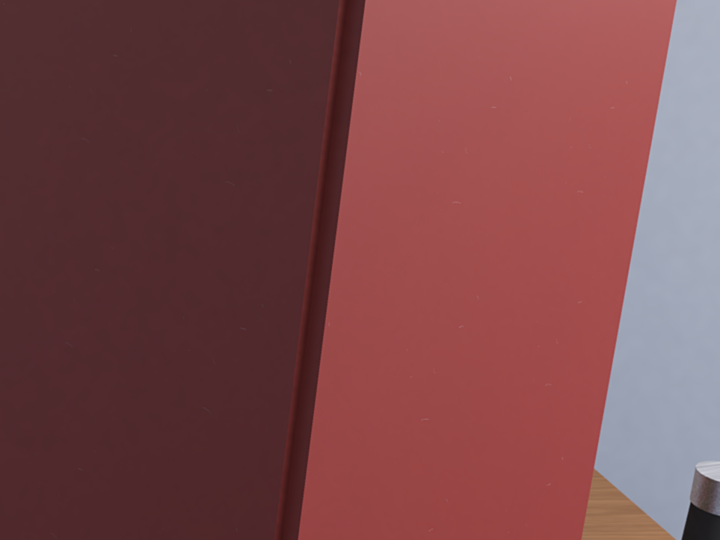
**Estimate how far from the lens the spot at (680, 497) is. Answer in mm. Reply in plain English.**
That's 3292mm.

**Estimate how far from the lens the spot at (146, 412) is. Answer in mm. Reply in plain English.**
Around 433mm.

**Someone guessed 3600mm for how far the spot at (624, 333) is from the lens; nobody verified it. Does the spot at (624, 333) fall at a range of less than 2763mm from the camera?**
no

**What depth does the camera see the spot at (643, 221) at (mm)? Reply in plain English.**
It's roughly 3253mm from the lens.

